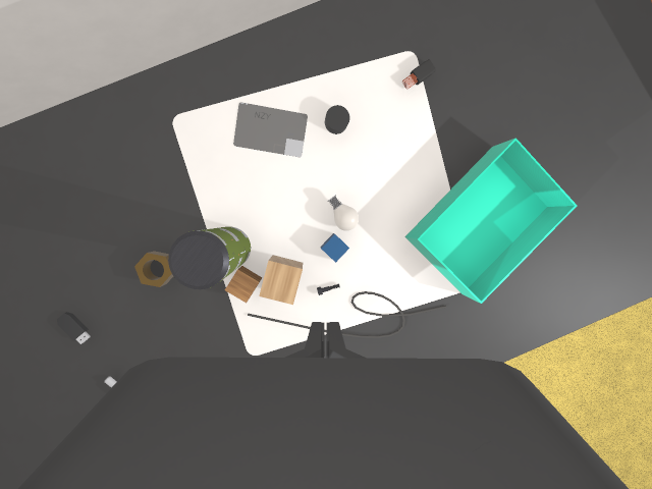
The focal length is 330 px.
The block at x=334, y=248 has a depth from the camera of 41cm.
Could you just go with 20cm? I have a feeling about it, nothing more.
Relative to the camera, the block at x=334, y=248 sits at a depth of 41cm.
